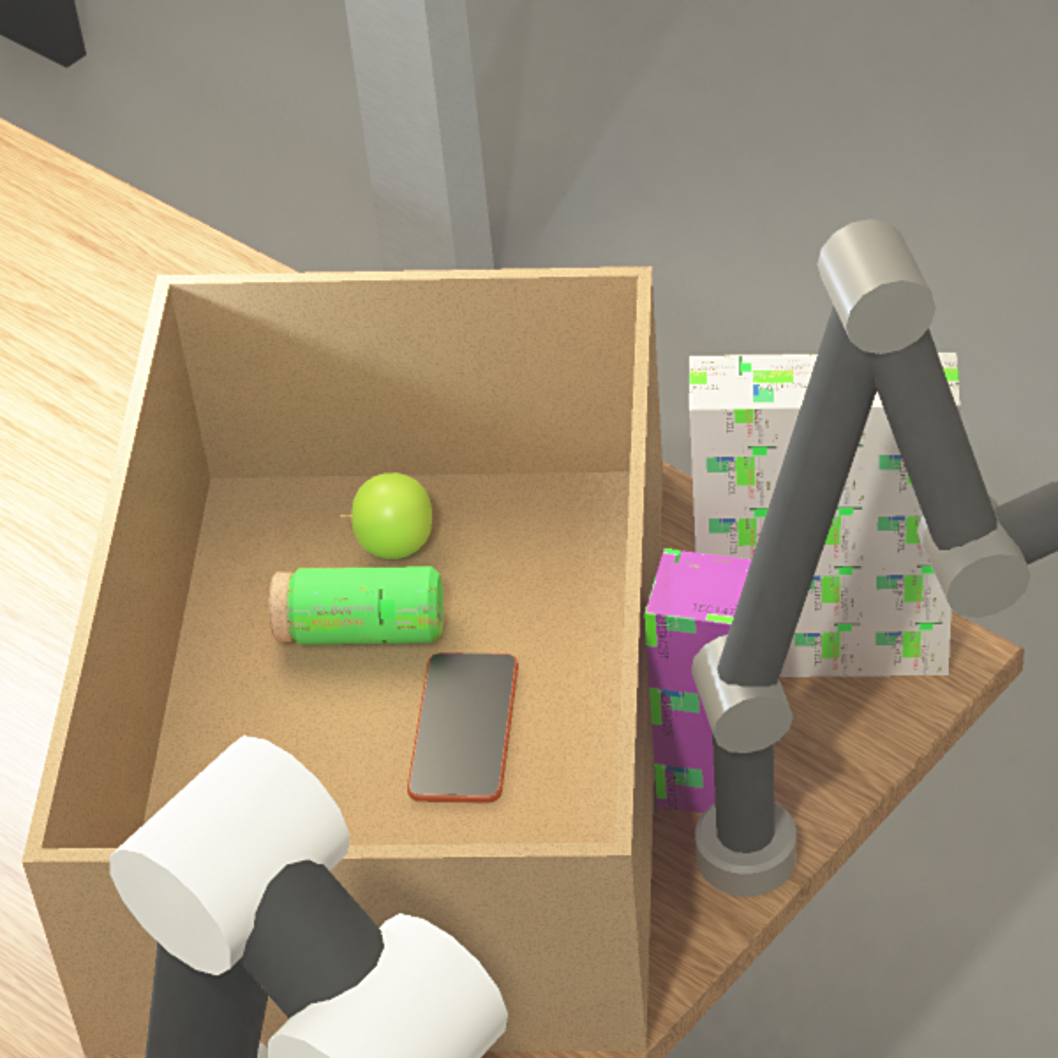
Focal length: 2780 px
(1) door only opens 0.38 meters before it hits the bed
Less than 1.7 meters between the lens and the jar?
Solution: No.
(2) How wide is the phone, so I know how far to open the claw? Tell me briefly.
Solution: Approximately 0.07 meters.
